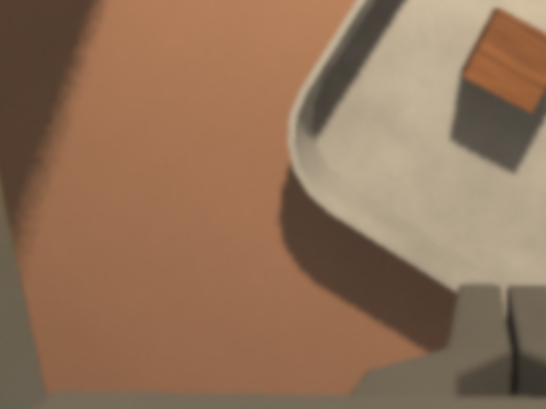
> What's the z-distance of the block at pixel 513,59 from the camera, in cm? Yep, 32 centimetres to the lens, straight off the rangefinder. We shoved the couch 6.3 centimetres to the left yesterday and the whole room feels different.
32 centimetres
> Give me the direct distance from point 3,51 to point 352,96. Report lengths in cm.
approx. 17 centimetres
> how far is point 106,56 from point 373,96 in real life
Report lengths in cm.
approx. 13 centimetres
